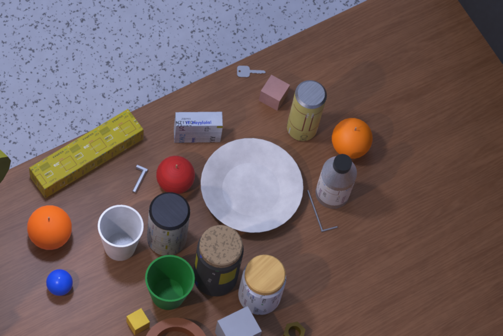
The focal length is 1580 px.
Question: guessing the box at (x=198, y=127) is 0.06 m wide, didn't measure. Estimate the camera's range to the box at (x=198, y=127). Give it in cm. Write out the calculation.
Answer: Real size: about 8.1 cm
Opposite edges: (174, 127), (222, 126)
Size in pixels = sqrt((222 - 174)^2 + (127 - 126)^2) = 48 px
Distance from the camera = focal length * real size / size in pixels = 1580 * 8.1 / 48 = 266.6 cm
